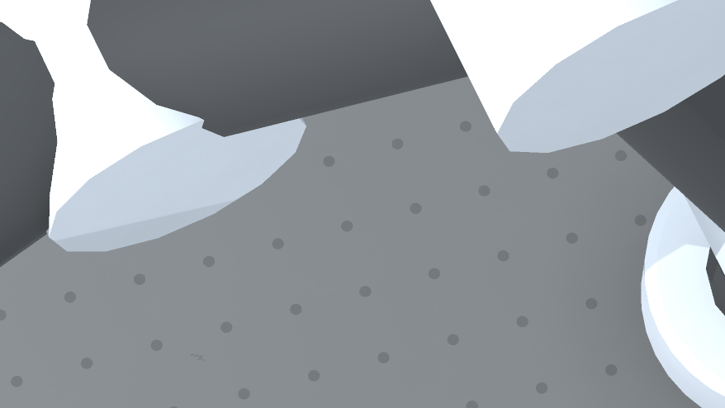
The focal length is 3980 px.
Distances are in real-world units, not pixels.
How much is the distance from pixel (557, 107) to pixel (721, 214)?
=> Measured in 3D, the distance from pixel (557, 107) to pixel (721, 214) is 233 millimeters.
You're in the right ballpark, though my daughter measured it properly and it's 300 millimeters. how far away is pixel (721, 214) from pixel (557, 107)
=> Pixel (557, 107) and pixel (721, 214) are 300 millimeters apart.
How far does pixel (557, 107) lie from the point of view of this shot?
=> Pixel (557, 107) is at a depth of 1244 millimeters.
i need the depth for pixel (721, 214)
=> The camera is separated from pixel (721, 214) by 1532 millimeters.
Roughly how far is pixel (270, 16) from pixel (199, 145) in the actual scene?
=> The straight-line distance between pixel (270, 16) and pixel (199, 145) is 94 millimeters.
